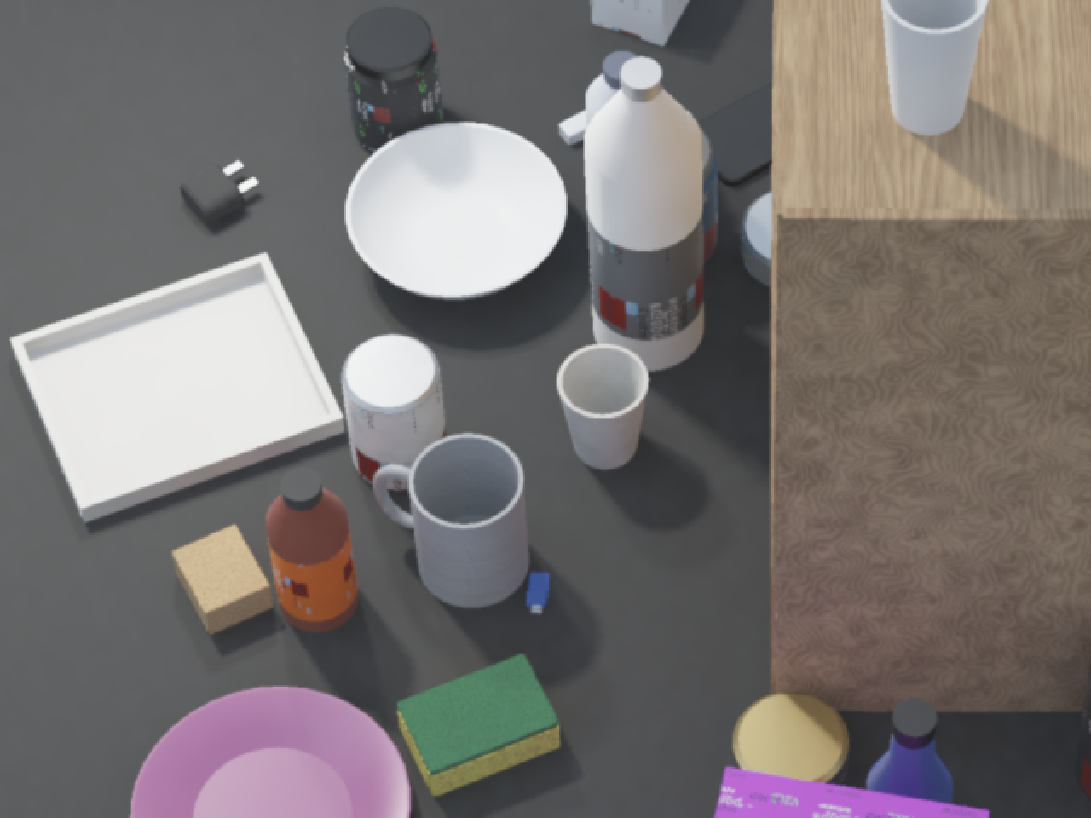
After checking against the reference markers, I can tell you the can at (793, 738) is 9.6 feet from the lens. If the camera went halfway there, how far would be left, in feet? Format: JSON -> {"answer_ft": 4.8}
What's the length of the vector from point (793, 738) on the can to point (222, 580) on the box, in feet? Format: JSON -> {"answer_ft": 1.5}
